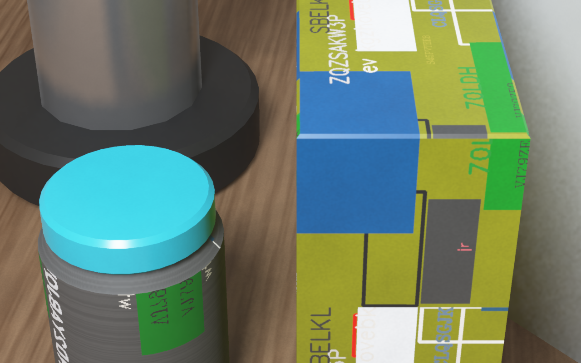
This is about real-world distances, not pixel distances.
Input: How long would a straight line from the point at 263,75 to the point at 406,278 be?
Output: 16.4 inches
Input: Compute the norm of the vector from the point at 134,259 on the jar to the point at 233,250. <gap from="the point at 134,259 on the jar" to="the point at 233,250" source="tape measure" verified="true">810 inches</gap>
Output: I think there's been a mix-up: it looks like 6.6 inches, not 810 inches.
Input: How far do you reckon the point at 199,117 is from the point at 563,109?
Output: 8.2 inches
